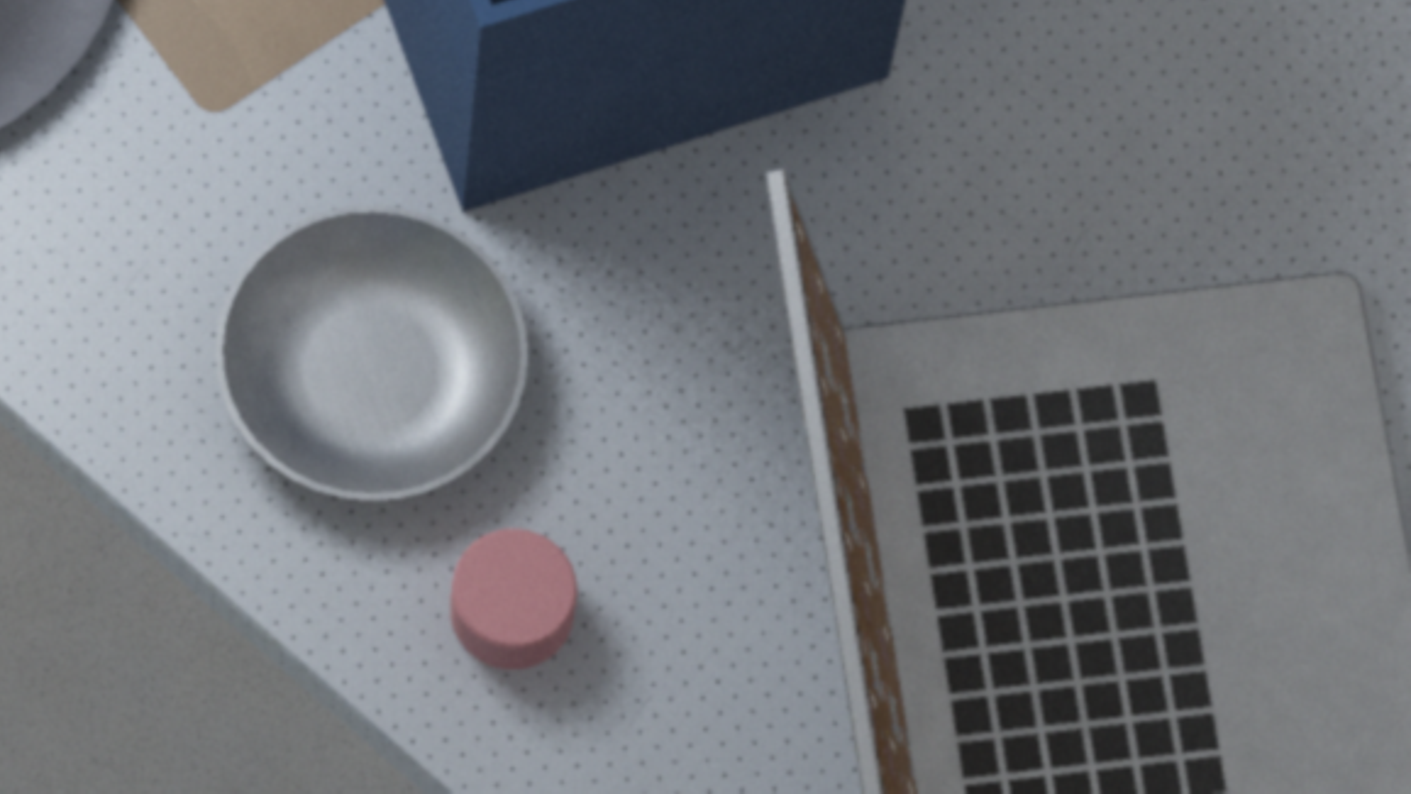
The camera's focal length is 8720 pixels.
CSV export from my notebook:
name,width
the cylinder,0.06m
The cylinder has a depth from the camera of 4.29m.
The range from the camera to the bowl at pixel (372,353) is 4.37m.
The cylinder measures 0.06m across.
